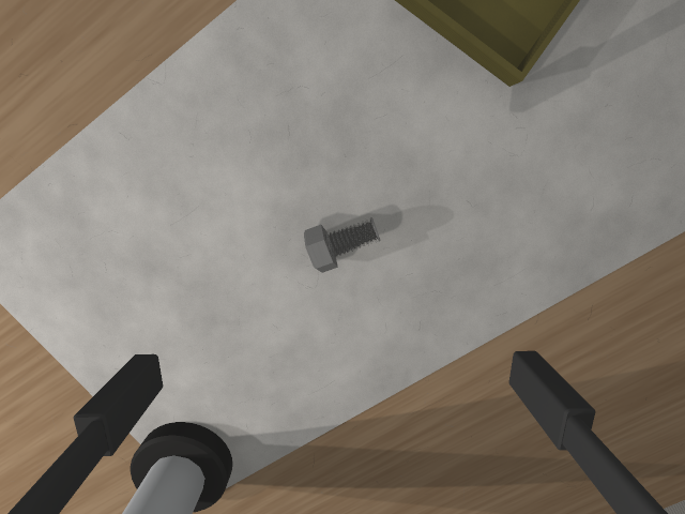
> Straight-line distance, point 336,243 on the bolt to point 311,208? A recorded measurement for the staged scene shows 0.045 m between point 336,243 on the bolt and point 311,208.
Using the given value, 0.045 m.
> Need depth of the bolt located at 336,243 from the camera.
The depth is 0.324 m.
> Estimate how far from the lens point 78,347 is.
That's 0.384 m.
